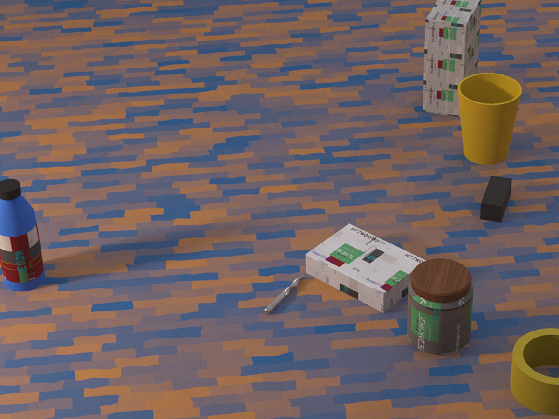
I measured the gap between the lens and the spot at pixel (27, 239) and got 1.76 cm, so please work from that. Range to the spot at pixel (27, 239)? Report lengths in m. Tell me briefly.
About 1.76 meters, going by the photo. Is 1.76 cm a typo?
